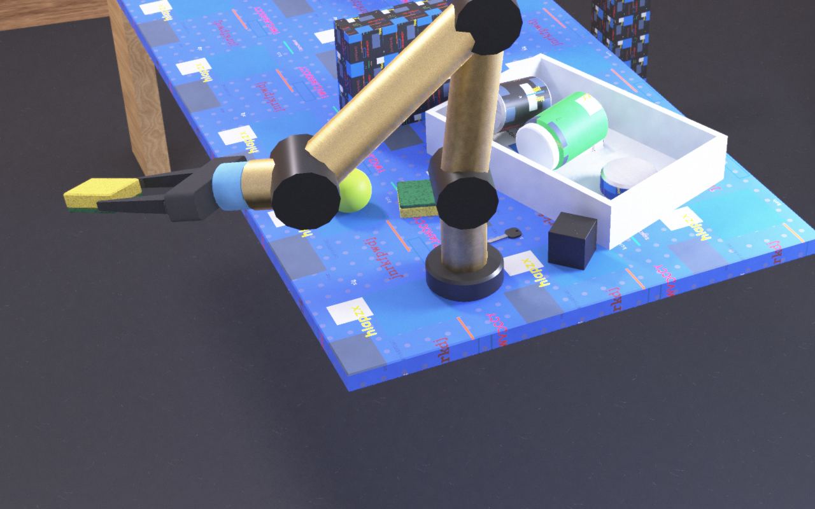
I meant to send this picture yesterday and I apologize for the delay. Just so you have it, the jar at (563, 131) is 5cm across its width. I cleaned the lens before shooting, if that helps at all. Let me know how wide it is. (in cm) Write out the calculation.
Actual size = 5.0 cm (as stated)
No estimate is needed, so the answer is 5.0 cm.
